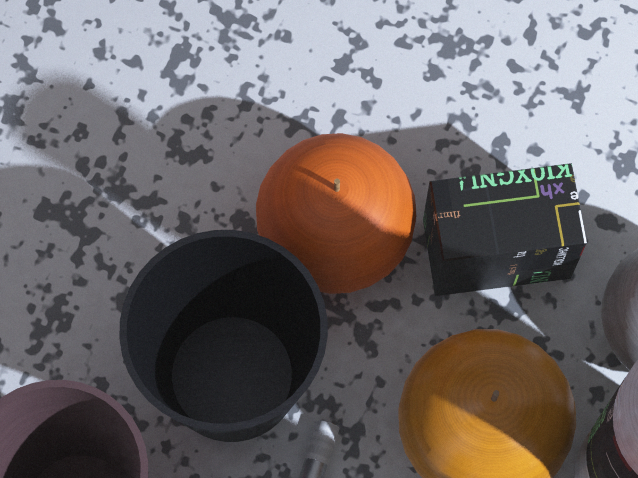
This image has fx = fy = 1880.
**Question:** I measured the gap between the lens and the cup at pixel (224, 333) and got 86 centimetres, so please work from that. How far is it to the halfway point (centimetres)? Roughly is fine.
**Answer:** 43

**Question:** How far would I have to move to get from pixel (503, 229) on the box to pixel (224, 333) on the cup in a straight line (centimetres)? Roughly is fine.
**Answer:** 14

